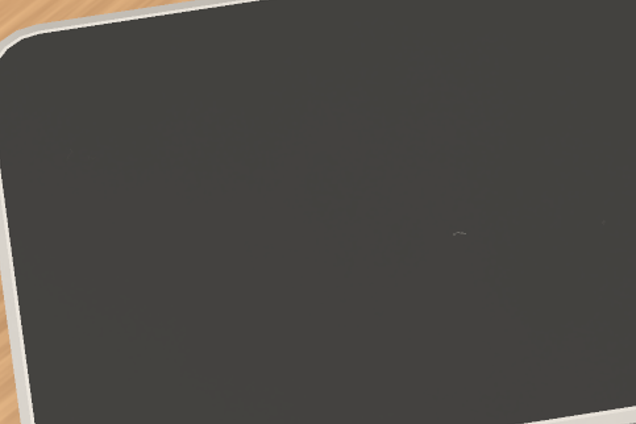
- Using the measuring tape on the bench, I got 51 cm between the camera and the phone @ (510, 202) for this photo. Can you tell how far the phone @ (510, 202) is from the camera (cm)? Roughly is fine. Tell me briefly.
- That's 51 cm.
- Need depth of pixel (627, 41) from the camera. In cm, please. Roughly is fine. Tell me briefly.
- That's 52 cm.
